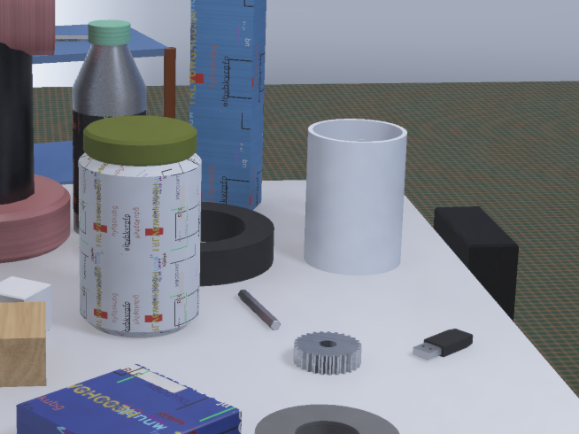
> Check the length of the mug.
4.5 inches.
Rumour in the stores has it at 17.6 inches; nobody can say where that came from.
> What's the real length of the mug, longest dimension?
4.5 inches.
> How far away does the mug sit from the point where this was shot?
39.5 inches.
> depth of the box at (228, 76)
44.1 inches.
